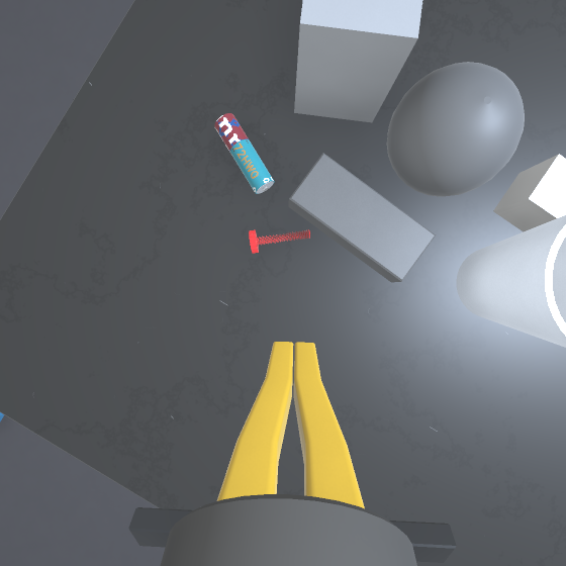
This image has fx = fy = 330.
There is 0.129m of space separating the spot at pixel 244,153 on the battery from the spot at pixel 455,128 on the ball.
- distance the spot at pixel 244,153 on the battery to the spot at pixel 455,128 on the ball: 0.129m
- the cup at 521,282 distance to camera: 0.162m
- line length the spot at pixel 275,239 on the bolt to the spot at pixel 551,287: 0.154m
